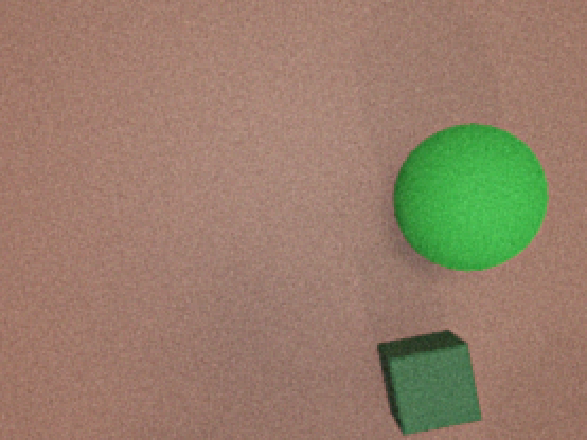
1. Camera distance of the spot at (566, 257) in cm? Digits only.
22.9
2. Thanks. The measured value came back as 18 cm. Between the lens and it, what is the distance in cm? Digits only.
18
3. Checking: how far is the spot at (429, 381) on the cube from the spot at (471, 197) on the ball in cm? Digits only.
4.5
